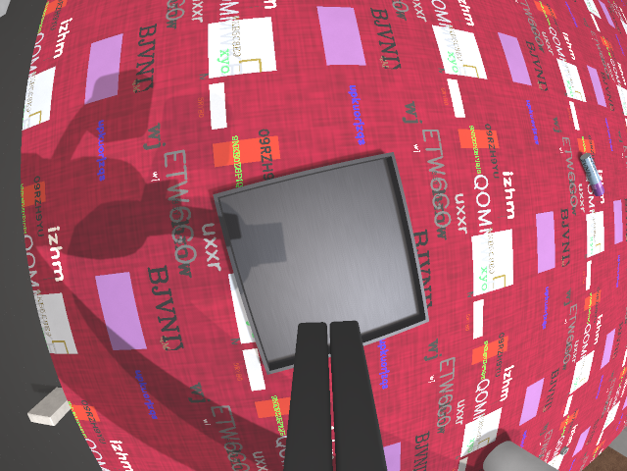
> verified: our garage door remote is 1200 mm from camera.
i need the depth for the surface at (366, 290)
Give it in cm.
20.4 centimetres
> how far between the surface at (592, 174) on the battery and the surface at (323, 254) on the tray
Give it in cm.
31.1 centimetres
